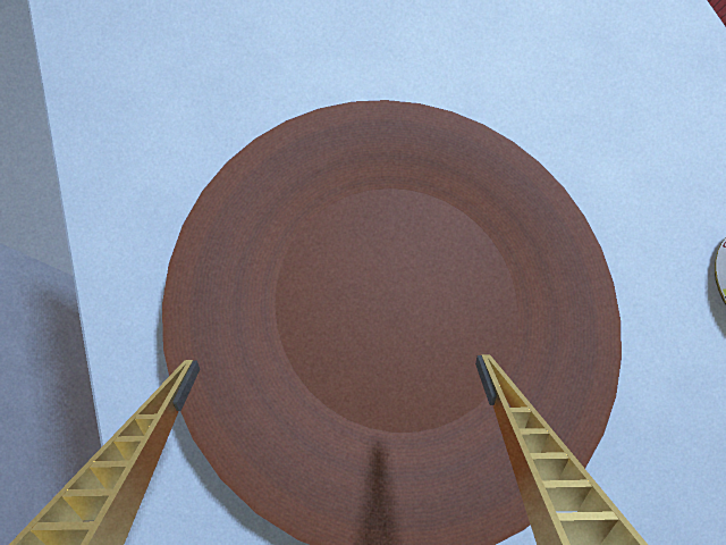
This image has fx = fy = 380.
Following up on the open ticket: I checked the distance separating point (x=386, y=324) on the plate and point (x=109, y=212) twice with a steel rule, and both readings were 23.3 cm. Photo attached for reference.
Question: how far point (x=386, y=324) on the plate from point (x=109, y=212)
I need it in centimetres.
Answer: 23.3 cm

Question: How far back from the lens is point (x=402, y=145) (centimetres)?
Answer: ~32.8 cm

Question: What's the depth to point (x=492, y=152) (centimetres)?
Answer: ~33 cm

